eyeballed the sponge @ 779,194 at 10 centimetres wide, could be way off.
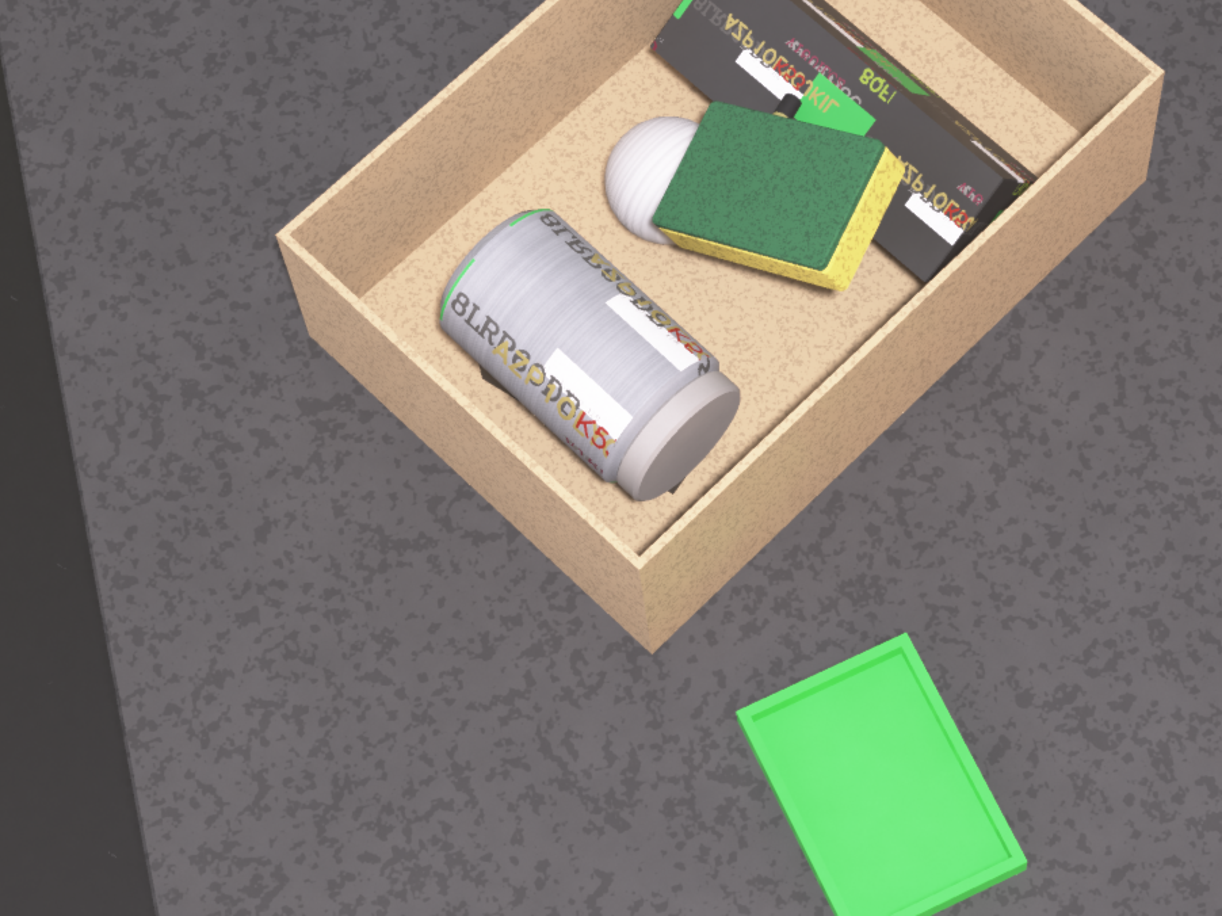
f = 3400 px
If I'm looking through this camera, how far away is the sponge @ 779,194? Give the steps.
True span ≈ 7.8 cm
Endpoints: (758, 267), (798, 121)
Apparent span = √((798 − 758)² + (267 − 121)²) = 151 px
Depth = focal length × true span / apparent span = 3400 × 7.8 / 151 = 175.6 cm
